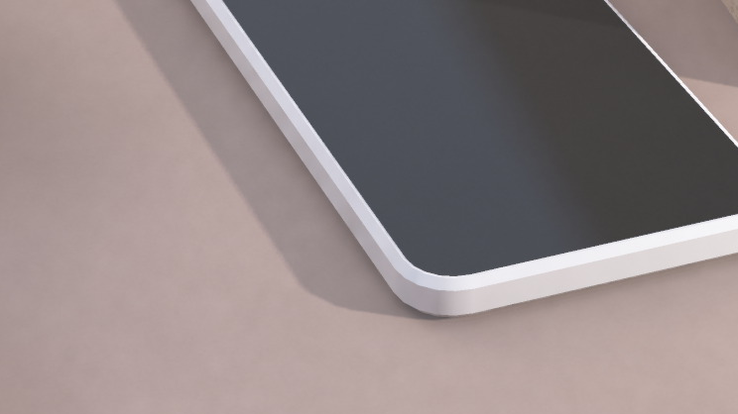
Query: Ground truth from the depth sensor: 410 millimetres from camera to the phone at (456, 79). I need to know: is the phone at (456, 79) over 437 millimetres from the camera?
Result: no
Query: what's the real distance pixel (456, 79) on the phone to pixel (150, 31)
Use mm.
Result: approx. 48 millimetres
